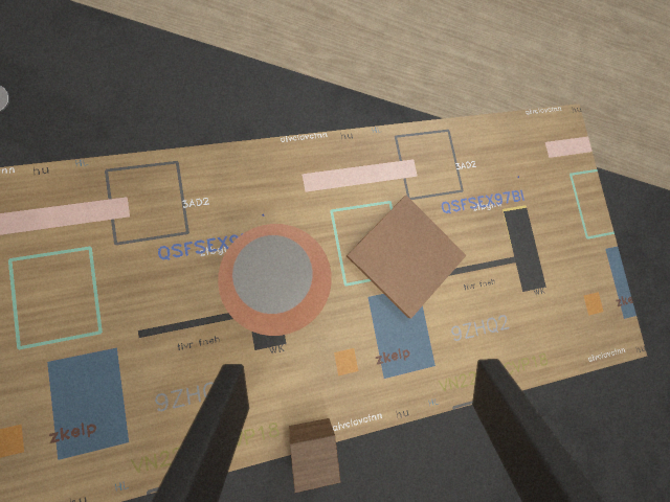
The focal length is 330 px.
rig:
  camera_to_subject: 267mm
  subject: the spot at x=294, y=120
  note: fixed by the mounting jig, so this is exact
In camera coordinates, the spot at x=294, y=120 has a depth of 267mm.
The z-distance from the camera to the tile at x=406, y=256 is 260mm.
